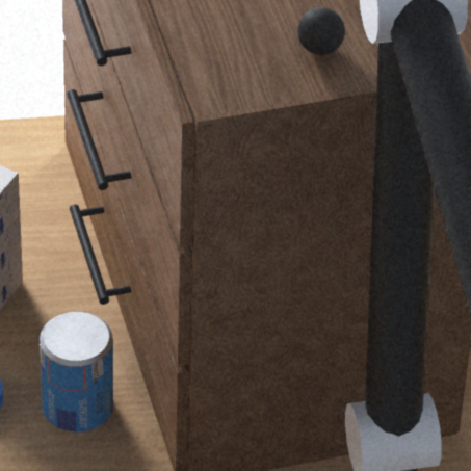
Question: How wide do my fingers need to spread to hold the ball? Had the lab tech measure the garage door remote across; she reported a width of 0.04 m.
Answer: Probably around 0.04 m.

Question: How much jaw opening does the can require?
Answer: Around 0.07 m across.

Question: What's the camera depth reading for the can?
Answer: Approximately 2.78 m.

